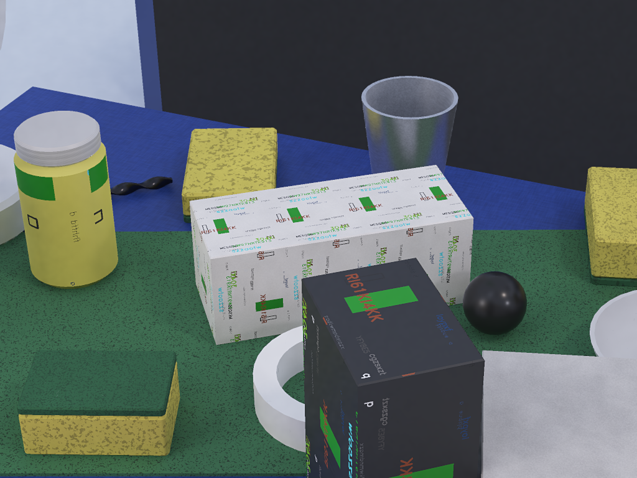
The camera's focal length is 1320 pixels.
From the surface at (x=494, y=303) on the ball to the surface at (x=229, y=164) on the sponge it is 27.9 centimetres.
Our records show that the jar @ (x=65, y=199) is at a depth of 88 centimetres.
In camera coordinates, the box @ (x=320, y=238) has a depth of 84.8 centimetres.
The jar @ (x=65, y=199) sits 88 centimetres from the camera.
